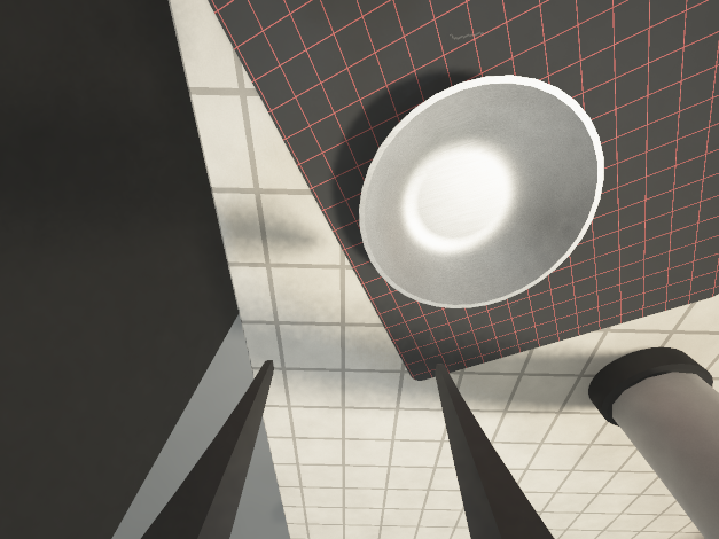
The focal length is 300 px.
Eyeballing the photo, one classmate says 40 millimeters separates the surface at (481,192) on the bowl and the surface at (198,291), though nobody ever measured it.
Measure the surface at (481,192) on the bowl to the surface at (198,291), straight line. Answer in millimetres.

840 millimeters.

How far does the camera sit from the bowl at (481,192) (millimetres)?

191 millimeters.

